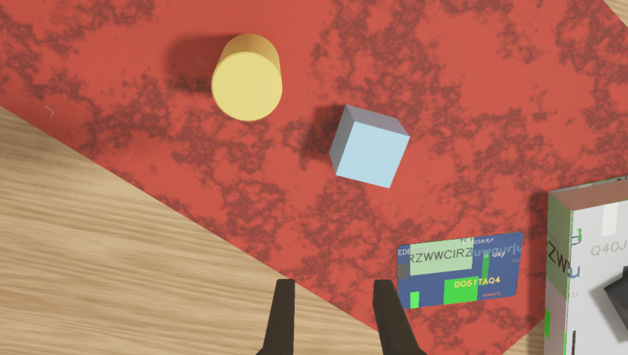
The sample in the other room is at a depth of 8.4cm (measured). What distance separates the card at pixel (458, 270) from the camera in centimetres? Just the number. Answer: 34.6
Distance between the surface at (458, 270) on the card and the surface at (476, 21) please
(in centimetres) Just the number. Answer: 16.6
